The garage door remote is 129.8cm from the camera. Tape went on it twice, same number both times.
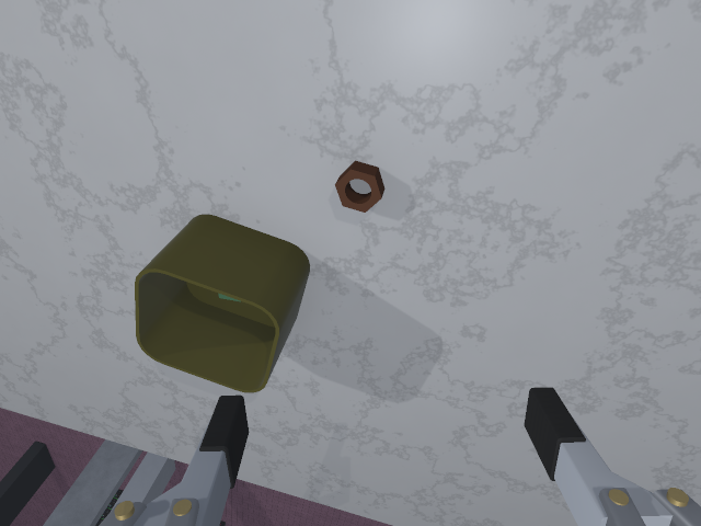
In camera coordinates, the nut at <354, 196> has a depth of 36.3cm.
